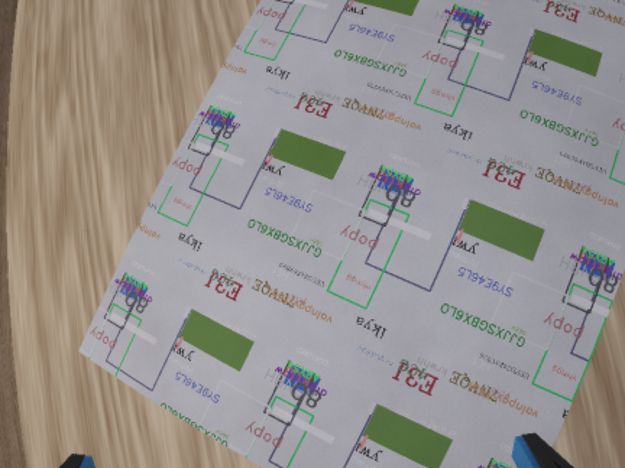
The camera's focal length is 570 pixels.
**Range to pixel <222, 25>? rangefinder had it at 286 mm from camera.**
286 mm

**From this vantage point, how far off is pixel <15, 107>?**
313 mm

